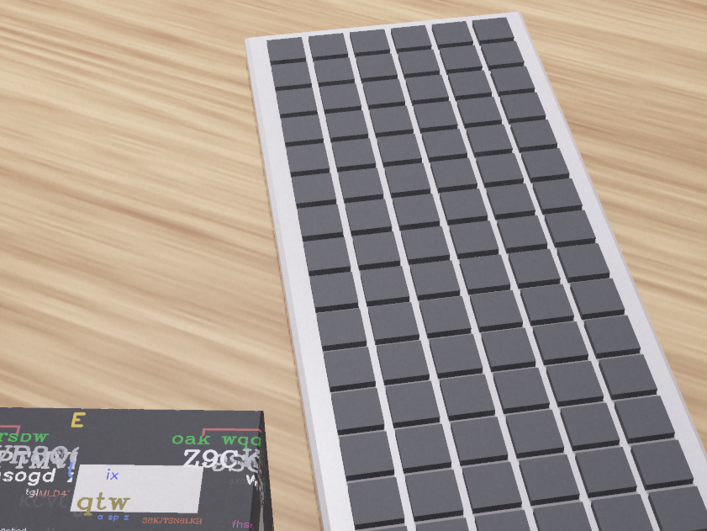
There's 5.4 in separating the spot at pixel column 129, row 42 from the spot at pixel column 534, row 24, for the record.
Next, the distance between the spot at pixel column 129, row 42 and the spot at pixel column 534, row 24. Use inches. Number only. 5.4
